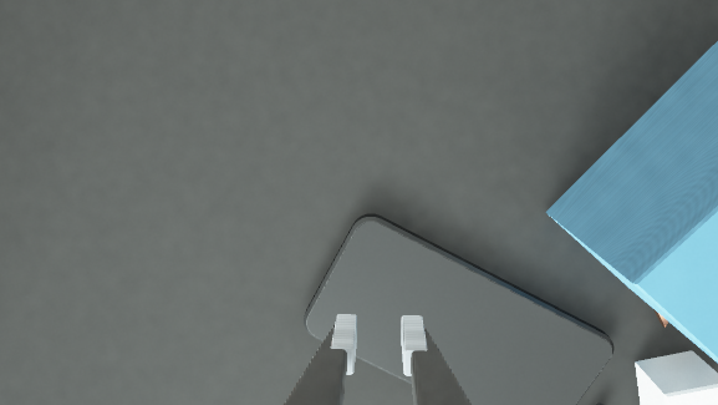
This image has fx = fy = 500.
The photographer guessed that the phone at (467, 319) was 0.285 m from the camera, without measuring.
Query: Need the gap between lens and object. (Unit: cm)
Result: Depth: 23.6 cm.
